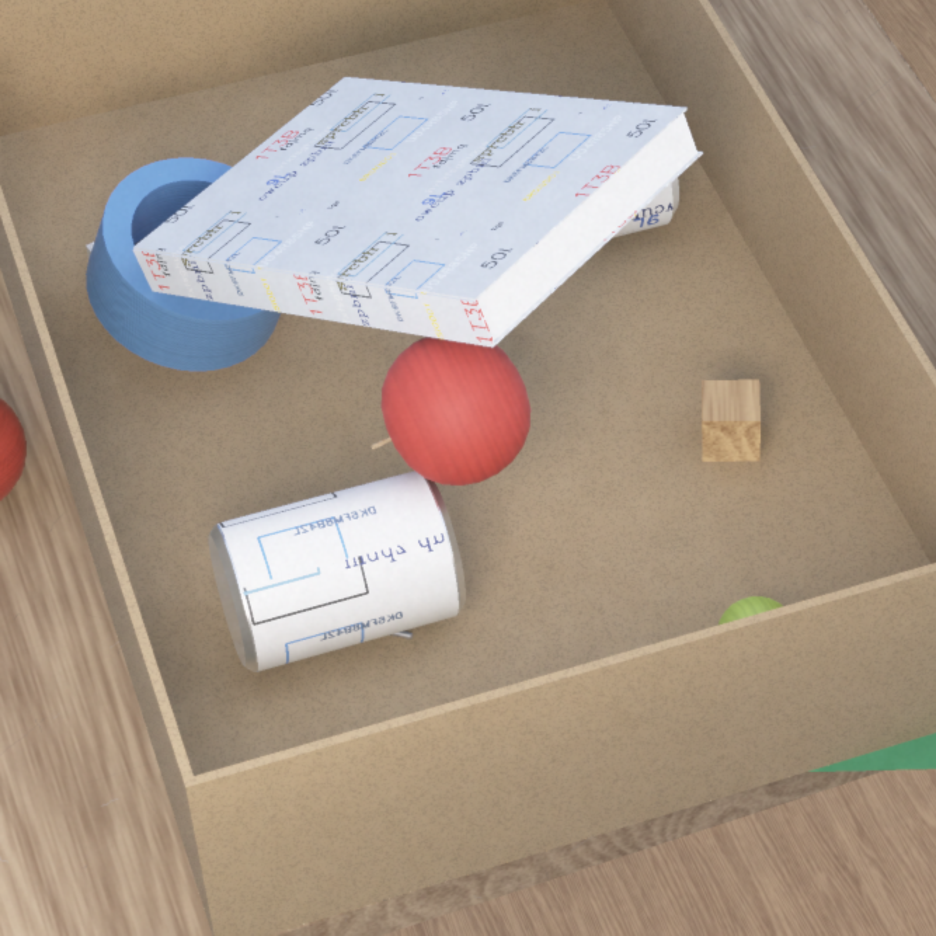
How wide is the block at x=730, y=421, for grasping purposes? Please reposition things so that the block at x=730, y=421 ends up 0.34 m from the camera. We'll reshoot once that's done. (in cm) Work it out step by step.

Distance from the camera ≈ 156.8 cm
Opposite edges: (702, 420), (759, 420)
Span in the image = 759 - 702 = 57 px
Focal length ≈ 3040 px
Actual span = distance from the camera · span in the image / focal length = 156.8 · 57 / 3040 = 2.9 cm
